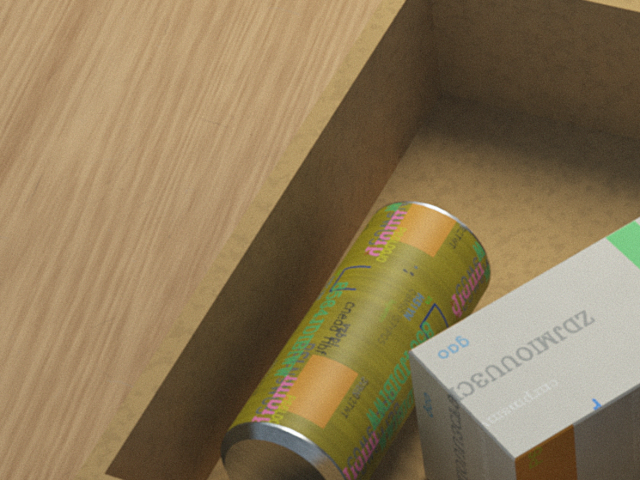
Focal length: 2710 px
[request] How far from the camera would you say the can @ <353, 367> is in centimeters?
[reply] Somewhere near 98.8 cm.
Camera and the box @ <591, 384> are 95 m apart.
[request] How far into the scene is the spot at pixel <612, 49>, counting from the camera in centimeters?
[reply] The spot at pixel <612, 49> sits about 110 cm away.
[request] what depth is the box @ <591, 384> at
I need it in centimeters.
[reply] That 95 m doesn't fit this picture. I'd estimate 94.8 cm.
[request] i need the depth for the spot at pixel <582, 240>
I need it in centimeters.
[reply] The spot at pixel <582, 240> sits about 109.5 cm away.
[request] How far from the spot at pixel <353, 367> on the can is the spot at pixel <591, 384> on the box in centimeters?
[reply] I'd say 9.2 cm.
